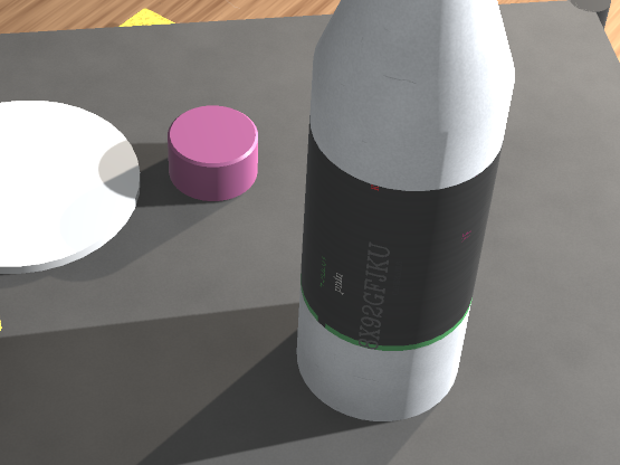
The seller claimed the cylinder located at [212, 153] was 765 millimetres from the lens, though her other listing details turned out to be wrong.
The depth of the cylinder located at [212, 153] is 553 millimetres.
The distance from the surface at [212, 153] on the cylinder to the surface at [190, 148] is 9 millimetres.
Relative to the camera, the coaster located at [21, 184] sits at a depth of 560 millimetres.
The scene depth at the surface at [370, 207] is 416 millimetres.
